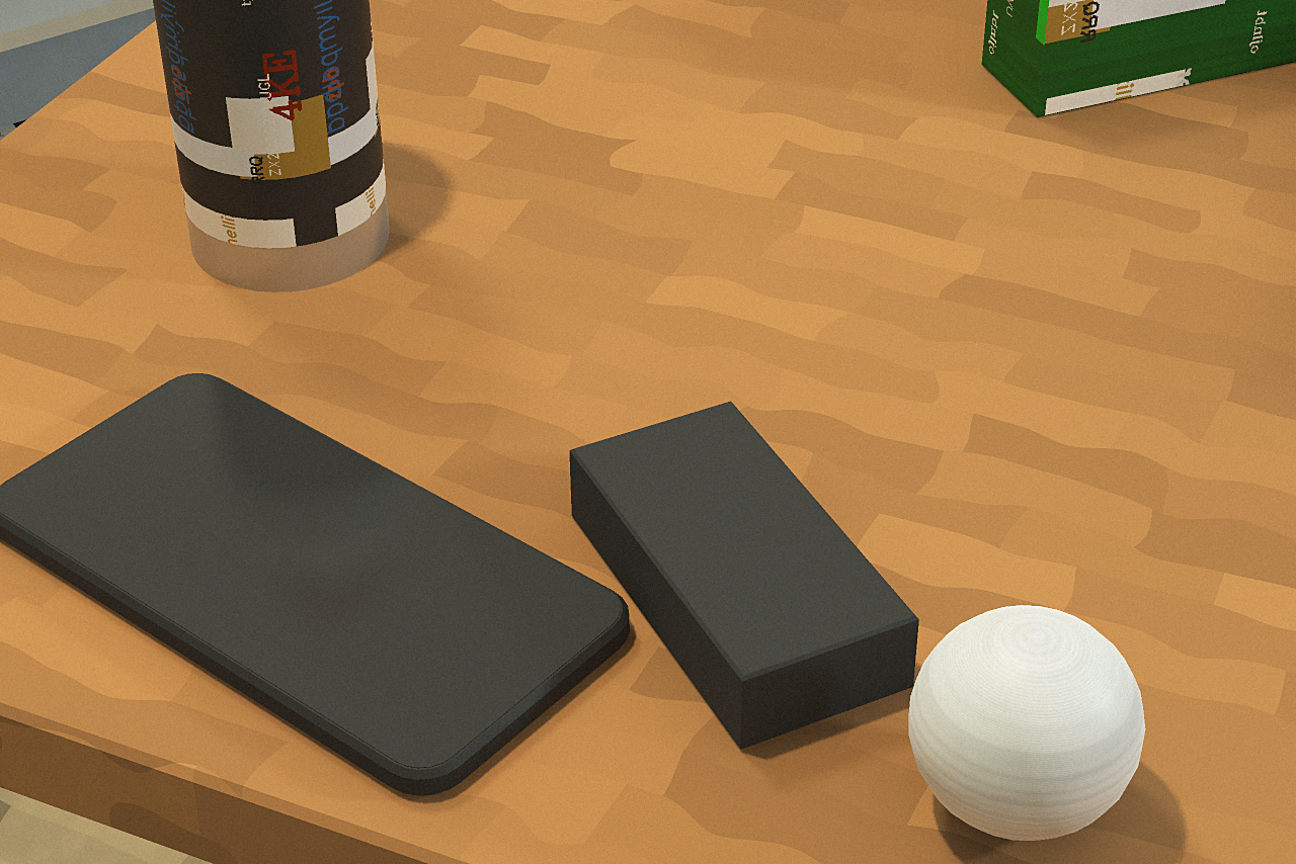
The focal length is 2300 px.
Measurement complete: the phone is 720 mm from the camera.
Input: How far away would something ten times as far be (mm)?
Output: 7200 mm
